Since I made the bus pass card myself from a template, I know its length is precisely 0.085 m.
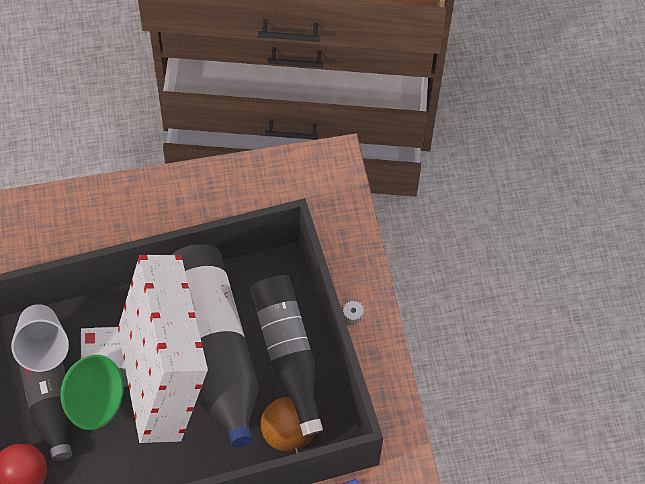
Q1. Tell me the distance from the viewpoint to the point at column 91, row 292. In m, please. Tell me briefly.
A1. Maybe 2.41 m.

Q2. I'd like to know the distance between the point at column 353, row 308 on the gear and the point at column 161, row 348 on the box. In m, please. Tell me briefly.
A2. Approximately 0.41 m.

